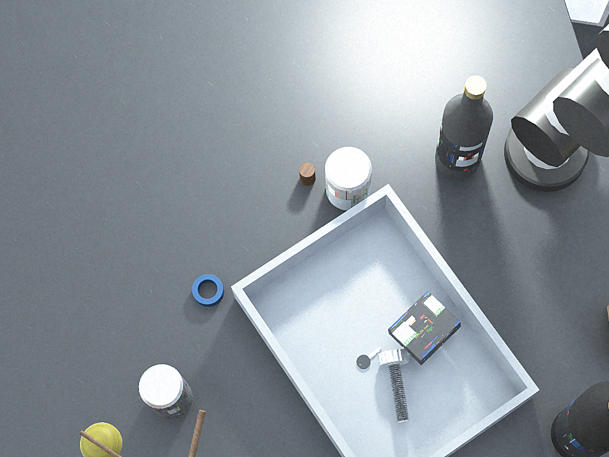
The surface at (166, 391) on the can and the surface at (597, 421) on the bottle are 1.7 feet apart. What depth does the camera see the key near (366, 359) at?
5.2 feet

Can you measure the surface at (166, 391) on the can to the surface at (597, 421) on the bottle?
1.7 feet

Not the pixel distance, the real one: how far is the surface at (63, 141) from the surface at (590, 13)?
4.3 feet

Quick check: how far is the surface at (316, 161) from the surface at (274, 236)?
0.4 feet

